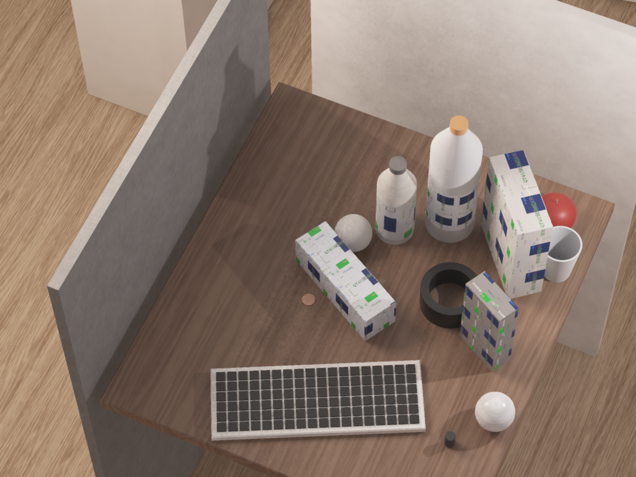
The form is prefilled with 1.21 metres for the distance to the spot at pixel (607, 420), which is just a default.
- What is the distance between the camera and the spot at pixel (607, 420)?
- 4.25 metres
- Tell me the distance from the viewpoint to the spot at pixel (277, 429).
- 3.26 metres
